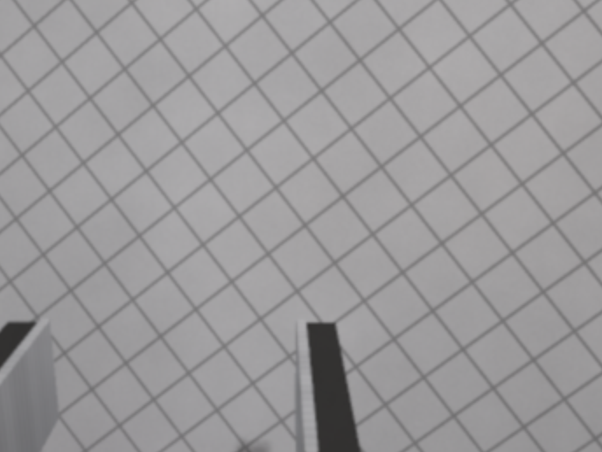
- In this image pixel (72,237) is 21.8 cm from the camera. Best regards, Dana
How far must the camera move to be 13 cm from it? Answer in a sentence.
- That comes to 8.8 cm.
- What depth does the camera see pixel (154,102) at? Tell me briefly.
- 20.8 cm from the camera.
